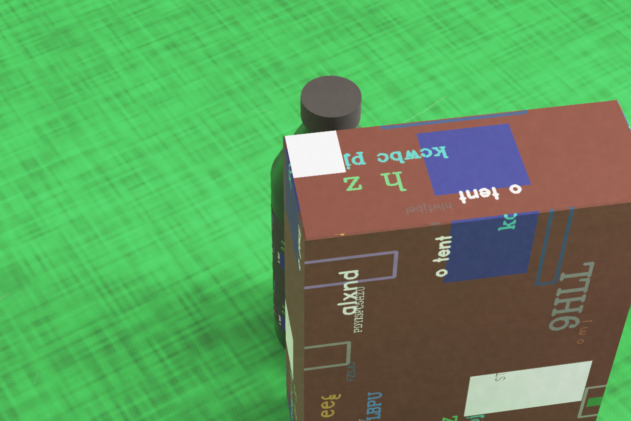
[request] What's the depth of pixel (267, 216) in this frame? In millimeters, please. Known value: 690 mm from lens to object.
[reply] I'll go with the given 690 mm.
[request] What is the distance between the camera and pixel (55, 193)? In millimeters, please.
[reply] Depth: 699 mm.
